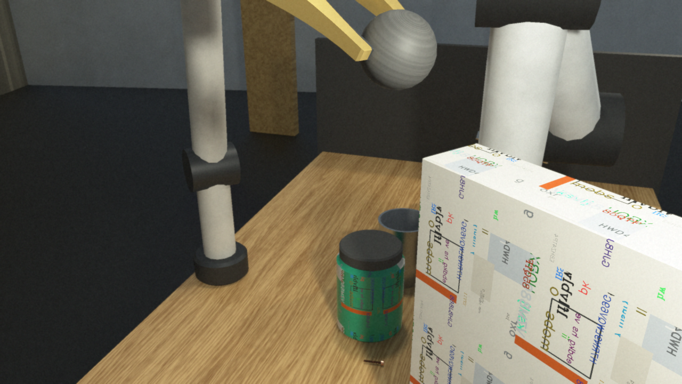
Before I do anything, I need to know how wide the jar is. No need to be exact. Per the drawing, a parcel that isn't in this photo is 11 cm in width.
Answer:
Around 8 cm, I'd say.
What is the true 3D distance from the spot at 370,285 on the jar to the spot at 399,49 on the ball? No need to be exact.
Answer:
Close to 39 cm.
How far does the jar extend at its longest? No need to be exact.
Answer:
It's 13 cm long.
